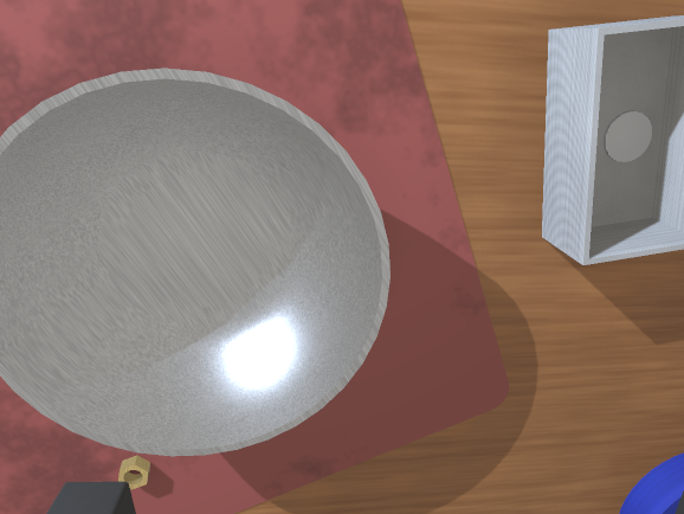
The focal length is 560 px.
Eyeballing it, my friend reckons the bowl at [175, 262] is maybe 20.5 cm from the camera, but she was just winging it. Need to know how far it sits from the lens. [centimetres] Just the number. 23.4
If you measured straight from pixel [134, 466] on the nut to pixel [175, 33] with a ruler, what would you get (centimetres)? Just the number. 19.1
